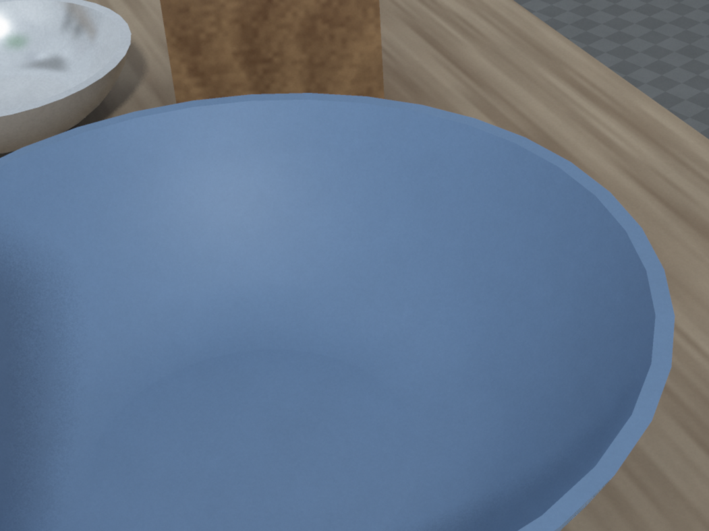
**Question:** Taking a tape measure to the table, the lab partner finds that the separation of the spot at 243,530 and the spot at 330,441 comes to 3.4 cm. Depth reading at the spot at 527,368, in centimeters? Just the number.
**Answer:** 30.3

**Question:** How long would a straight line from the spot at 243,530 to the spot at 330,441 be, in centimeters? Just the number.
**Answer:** 3.4

